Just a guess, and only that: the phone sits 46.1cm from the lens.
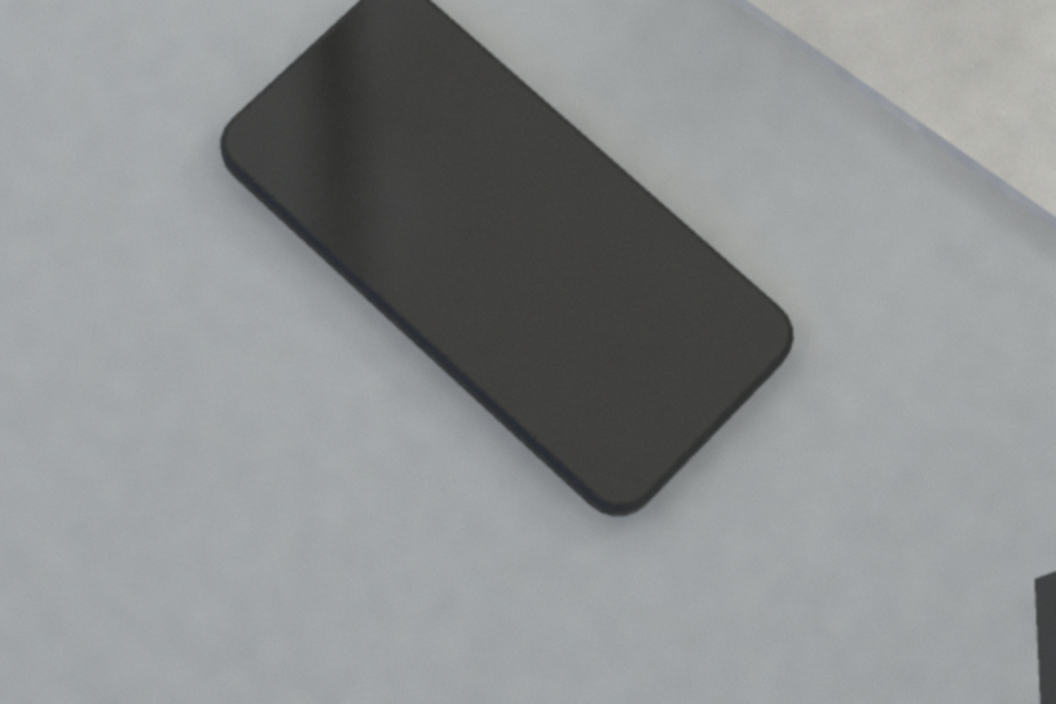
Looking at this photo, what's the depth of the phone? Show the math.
True size ≈ 7.5 cm
Edges: (414, 341), (595, 145)
Size in the image = √((595 − 414)² + (341 − 145)²) = 267 px
Focal length ≈ 2390 px
Distance from the camera = focal length × true size / size in the image = 2390 × 7.5 / 267 = 67.1 cm
